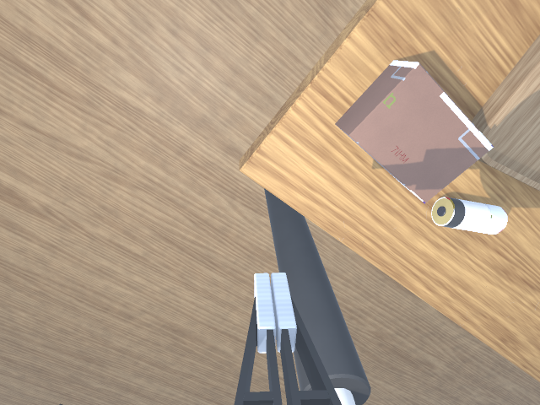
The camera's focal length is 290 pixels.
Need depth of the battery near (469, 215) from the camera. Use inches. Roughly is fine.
Maybe 10 inches.

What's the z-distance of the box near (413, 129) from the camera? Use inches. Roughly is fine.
The box near (413, 129) sits about 8 inches away.

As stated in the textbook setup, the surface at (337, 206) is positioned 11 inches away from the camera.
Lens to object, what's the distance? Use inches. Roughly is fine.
Based on your figure, 11 inches.

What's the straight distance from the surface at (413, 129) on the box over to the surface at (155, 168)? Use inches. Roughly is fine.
I get 39 inches.

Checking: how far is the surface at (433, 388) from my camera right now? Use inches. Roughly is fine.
That's 75 inches.

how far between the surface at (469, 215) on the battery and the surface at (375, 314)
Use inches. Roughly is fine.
It comes to 56 inches.

